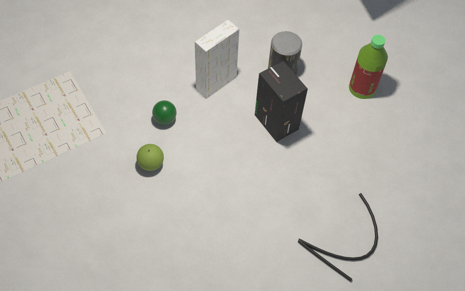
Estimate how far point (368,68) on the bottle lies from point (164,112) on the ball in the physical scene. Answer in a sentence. The distance is about 1.6 feet.
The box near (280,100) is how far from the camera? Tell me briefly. Approximately 4.5 feet.
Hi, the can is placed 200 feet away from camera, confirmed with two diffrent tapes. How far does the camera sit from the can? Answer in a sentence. It looks closer to 4.9 feet, so I'd double-check that 200 feet.
